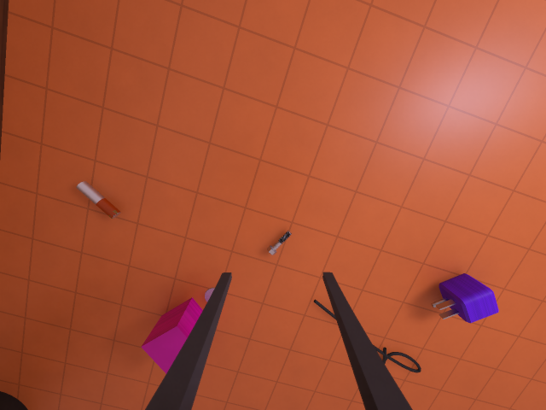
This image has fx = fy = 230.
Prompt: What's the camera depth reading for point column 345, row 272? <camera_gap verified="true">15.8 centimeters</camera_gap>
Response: 15.8 centimeters

